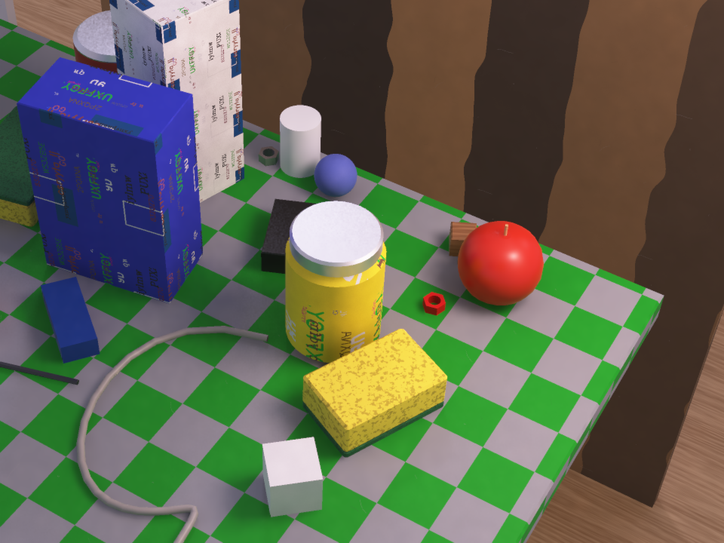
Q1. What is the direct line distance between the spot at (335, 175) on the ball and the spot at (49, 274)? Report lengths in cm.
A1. 25 cm.

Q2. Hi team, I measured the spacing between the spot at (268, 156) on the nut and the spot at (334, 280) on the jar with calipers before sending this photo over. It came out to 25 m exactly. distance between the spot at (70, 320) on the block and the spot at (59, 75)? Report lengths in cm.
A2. 18.5 cm.

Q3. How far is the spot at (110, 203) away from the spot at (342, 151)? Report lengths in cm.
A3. 72.7 cm.

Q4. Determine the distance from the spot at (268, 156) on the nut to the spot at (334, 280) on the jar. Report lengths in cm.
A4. 25 m can't be right. It looks like about 25.3 cm.

